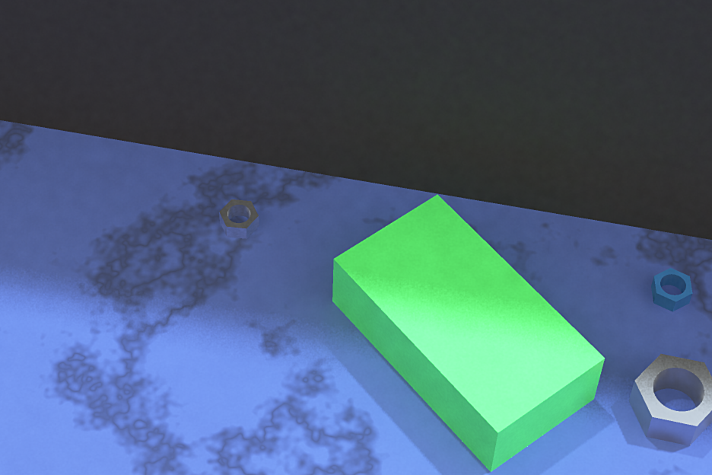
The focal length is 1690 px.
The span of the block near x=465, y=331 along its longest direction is 6.8 centimetres.
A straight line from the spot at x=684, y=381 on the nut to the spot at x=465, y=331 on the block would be 5.9 centimetres long.
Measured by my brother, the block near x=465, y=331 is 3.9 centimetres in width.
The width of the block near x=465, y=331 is 3.9 centimetres.
